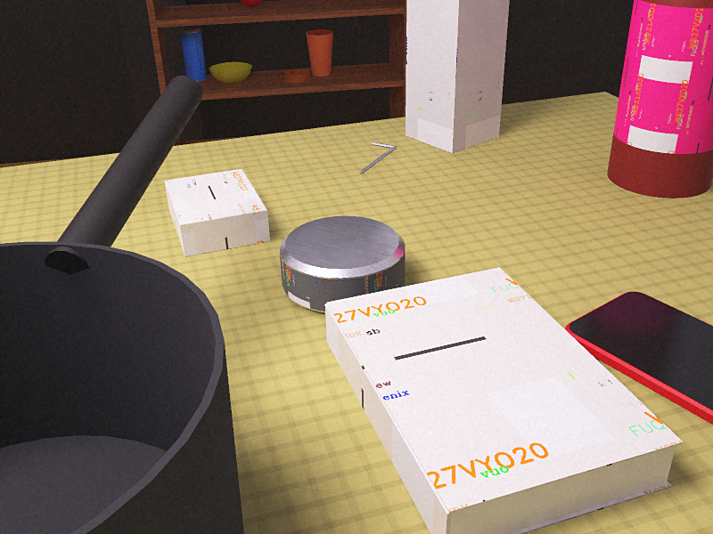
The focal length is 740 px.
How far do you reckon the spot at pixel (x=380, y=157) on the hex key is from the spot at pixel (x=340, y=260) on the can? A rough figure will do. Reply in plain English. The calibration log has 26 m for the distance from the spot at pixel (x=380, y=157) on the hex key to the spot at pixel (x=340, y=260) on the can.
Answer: About 26 cm, going by the photo. Is 26 m a typo?
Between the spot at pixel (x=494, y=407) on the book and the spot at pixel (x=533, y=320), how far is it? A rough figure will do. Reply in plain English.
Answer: Around 8 cm.
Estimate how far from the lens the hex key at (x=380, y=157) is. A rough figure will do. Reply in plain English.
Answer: Around 72 cm.
